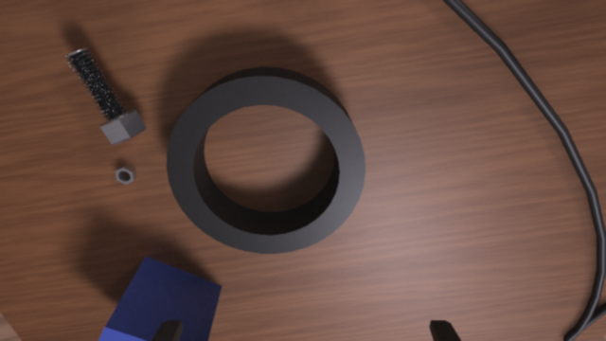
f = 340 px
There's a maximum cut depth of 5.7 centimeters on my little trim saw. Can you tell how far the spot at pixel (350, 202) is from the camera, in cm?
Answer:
Roughly 18.7 centimeters.
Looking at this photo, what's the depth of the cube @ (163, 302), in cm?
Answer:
The cube @ (163, 302) sits about 21 centimeters away.
